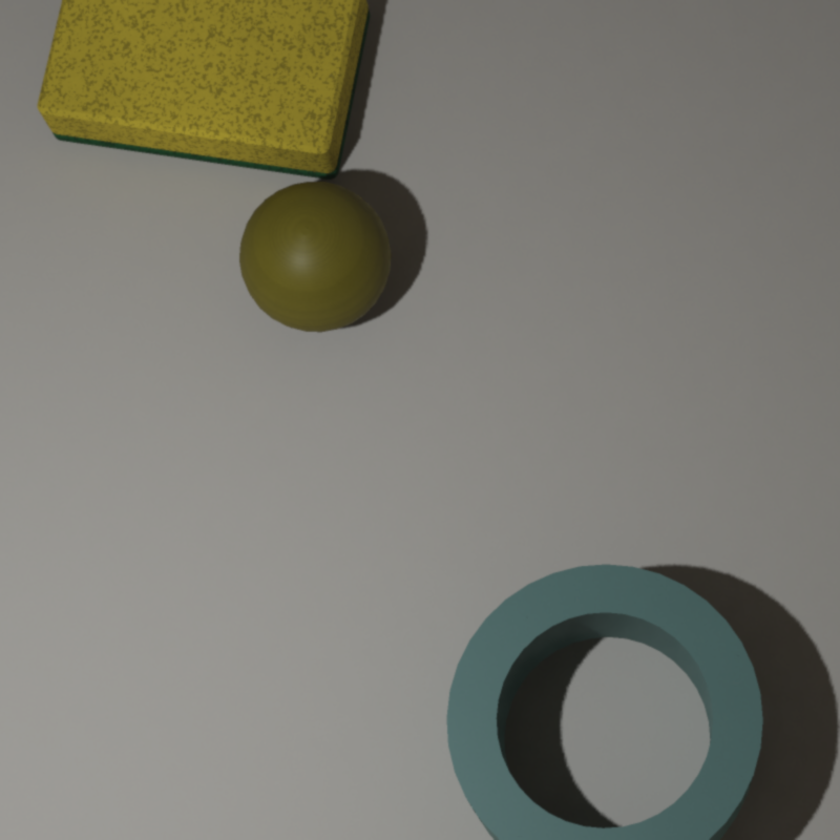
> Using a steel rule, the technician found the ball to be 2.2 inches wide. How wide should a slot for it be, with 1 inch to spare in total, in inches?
3.2 inches.
